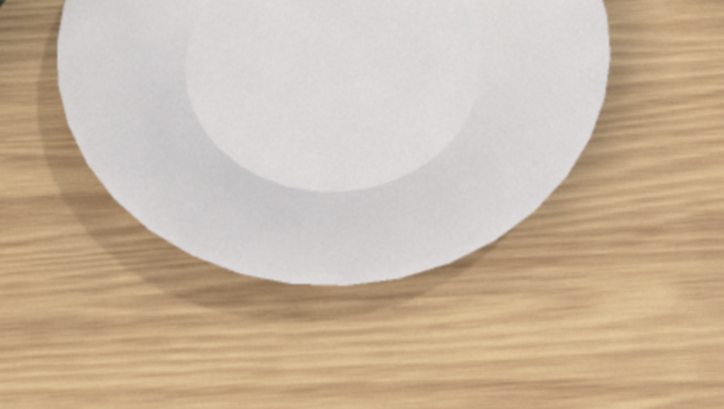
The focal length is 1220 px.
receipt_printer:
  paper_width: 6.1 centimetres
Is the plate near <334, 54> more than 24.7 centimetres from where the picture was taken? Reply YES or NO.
YES.
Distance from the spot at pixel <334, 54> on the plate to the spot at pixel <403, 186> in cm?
4.6
